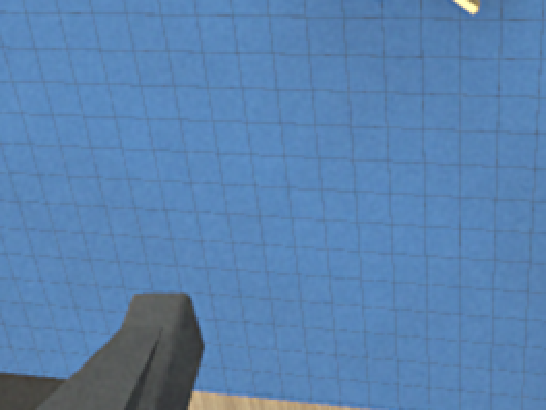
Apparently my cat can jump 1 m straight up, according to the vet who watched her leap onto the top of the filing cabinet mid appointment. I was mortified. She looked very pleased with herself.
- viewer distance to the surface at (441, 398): 0.238 m
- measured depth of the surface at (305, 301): 0.236 m
